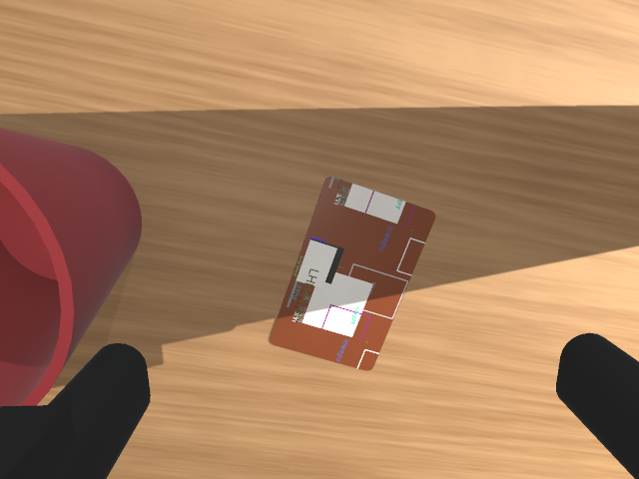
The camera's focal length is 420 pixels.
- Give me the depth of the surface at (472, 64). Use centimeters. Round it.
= 18
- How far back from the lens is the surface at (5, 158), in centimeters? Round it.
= 10
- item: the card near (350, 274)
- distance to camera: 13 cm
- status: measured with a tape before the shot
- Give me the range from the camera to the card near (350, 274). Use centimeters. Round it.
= 13
